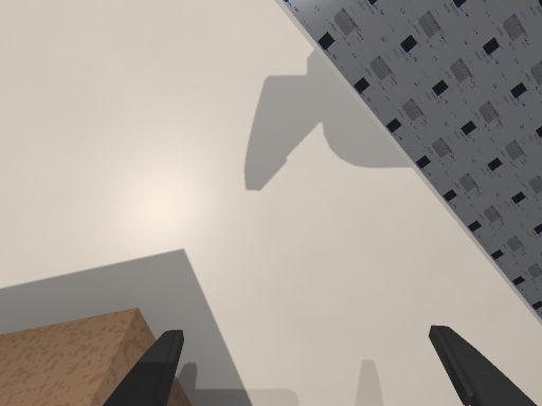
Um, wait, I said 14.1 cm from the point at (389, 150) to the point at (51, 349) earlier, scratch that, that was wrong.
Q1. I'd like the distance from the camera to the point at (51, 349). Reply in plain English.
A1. Approximately 17.9 cm.

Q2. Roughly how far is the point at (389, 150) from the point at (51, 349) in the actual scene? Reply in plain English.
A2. ~18.7 cm

